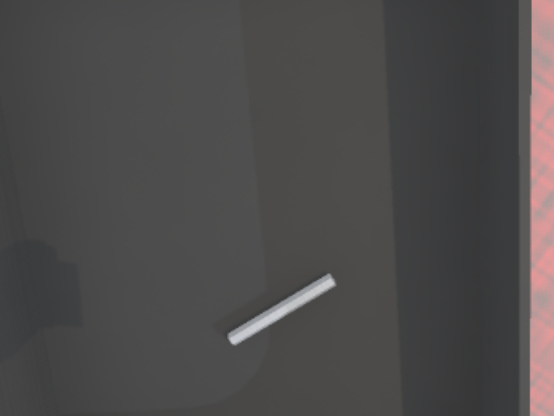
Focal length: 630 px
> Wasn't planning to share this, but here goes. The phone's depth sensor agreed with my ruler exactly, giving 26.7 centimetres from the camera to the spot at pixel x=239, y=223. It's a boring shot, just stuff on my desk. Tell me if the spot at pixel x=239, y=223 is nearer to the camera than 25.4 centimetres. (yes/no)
no
